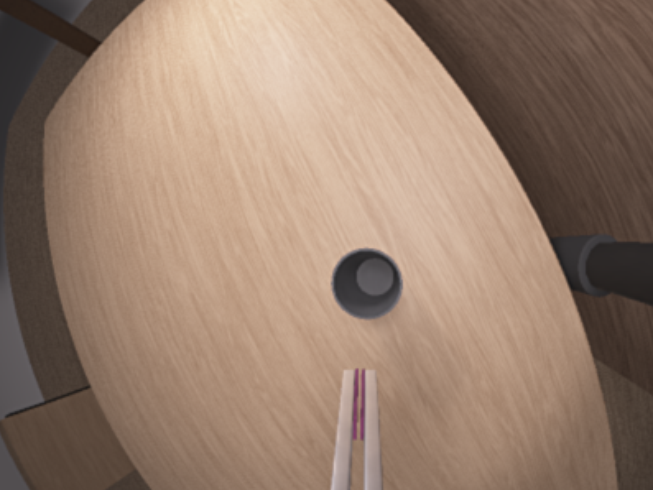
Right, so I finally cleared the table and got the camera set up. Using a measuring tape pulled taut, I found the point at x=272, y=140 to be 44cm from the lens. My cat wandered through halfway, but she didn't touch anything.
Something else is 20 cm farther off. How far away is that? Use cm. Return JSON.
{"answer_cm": 64}
